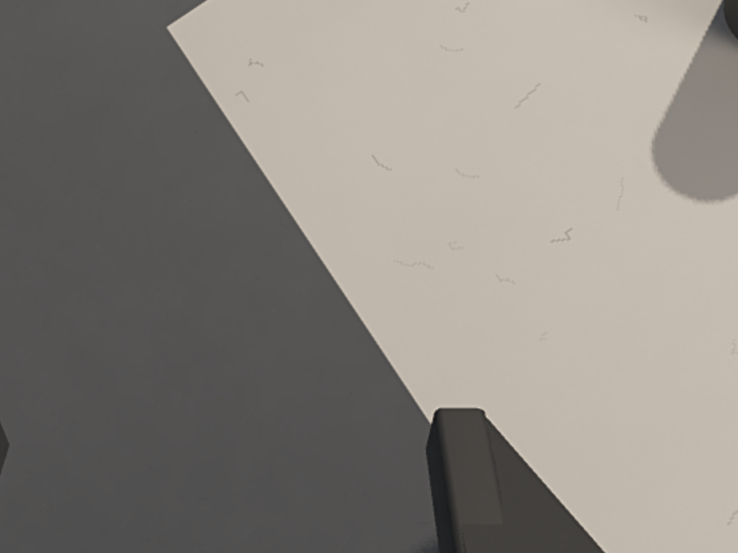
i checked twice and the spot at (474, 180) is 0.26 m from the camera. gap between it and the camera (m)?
0.26

